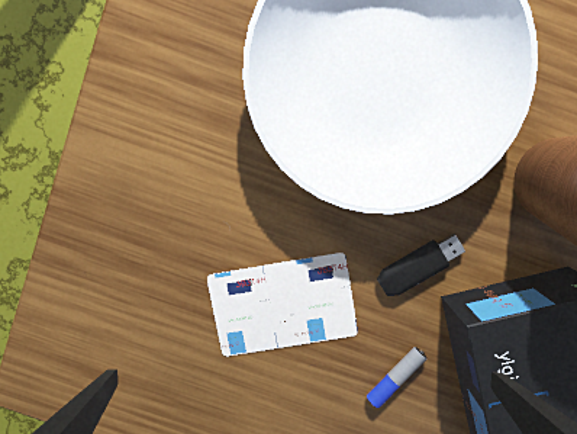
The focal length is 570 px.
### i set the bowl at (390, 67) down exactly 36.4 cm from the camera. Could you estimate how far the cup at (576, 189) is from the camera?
28.6 cm

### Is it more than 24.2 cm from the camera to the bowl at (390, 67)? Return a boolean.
true

